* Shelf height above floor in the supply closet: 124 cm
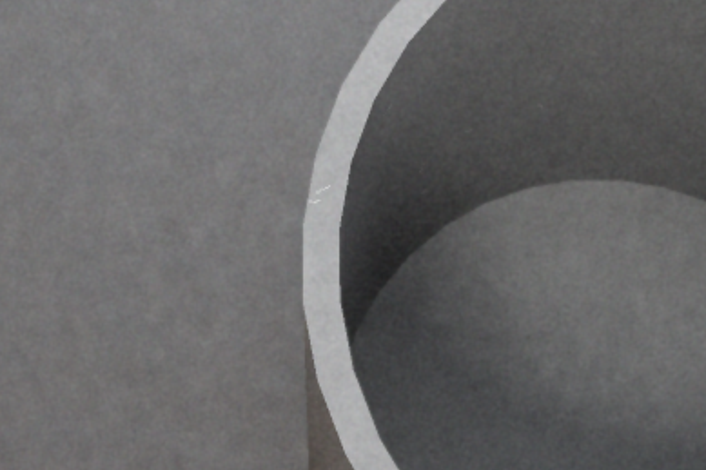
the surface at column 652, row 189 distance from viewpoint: 25 cm
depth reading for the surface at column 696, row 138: 23 cm
